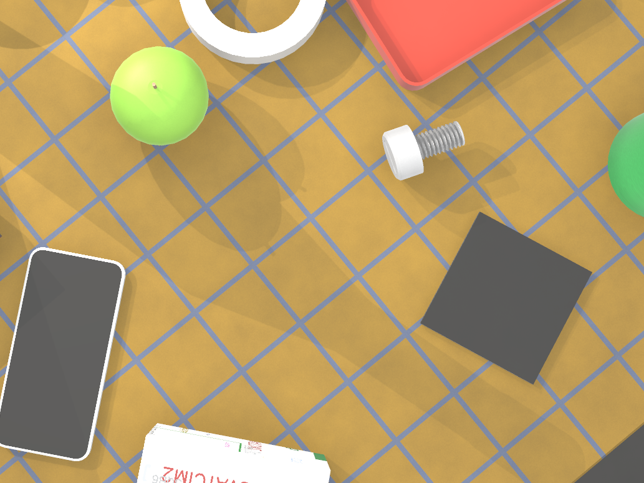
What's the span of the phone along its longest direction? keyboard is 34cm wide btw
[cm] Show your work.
Depth ~ 82.2 cm
Endpoints: (39, 454), (79, 254)
Span in the image = sqrt((79 - 39)**2 + (454 - 254)**2) = 204 px
Focal length ~ 1100 px
Physical span = depth * span in the image / focal length = 82.2 * 204 / 1100 = 15.2 cm
